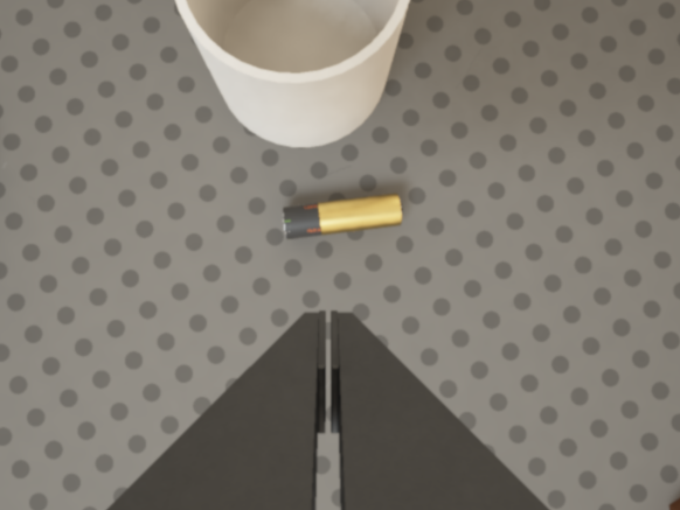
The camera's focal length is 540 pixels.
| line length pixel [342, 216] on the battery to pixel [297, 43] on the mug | 8.3 cm |
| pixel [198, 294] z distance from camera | 23.9 cm |
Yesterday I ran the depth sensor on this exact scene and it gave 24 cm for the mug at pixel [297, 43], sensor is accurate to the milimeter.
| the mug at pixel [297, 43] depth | 24 cm |
